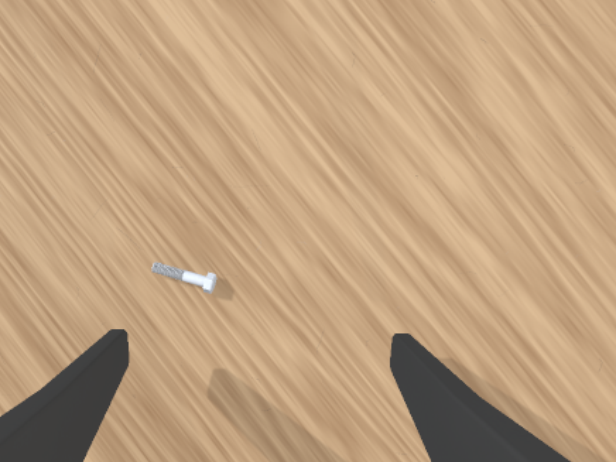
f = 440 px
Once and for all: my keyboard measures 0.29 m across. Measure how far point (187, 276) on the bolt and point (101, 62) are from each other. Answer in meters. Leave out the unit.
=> 0.1
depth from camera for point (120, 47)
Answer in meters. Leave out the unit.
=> 0.19
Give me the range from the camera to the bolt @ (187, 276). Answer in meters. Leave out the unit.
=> 0.18
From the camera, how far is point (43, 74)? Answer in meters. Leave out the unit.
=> 0.19
